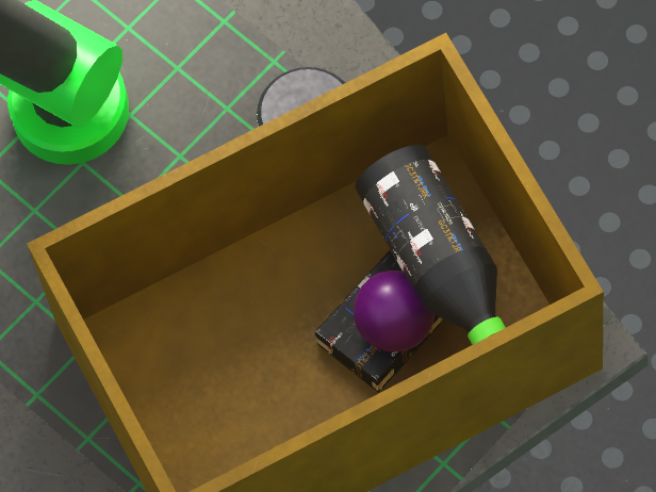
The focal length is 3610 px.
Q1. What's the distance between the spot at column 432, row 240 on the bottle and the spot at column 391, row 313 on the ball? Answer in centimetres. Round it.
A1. About 7 centimeters.

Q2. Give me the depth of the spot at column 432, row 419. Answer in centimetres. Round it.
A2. 288 centimeters from the camera.

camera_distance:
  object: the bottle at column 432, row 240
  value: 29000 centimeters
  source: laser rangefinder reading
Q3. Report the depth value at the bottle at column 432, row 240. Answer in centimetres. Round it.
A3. Roughly 288 centimeters. The 29000 centimeters figure must have the wrong number or unit.

